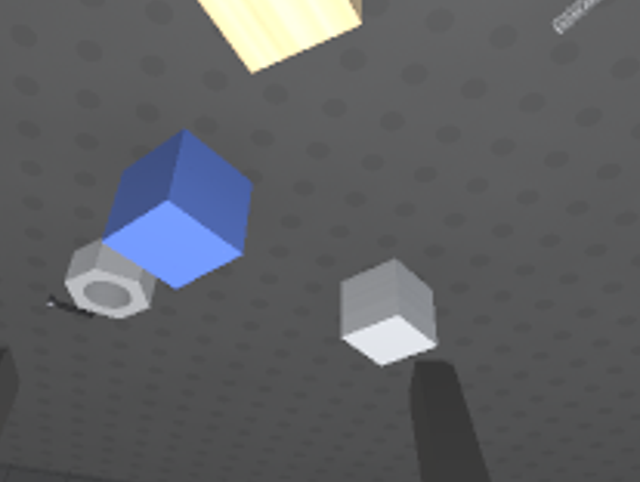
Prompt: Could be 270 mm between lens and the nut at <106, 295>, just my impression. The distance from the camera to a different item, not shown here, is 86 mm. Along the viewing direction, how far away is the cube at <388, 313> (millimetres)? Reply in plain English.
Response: Its depth is about 280mm.

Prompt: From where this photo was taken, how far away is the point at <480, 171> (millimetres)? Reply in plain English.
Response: Roughly 253mm from the viewpoint.

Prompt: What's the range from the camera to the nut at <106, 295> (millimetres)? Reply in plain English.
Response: 303mm.

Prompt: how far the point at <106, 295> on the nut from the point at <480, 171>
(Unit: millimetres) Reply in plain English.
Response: 168mm

